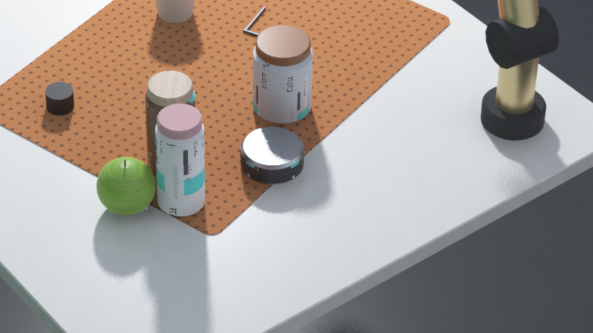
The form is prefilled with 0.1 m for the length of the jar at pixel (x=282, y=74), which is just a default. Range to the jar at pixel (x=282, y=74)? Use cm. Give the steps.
Physical size: about 13.4 cm
Edge pixels: (281, 123), (283, 25)
Apparent size = sqrt((283 - 281)^2 + (123 - 25)^2) = 98 px
Focal length: about 2040 px
Depth = focal length * physical size / apparent size = 2040 * 13.4 / 98 = 278.9 cm
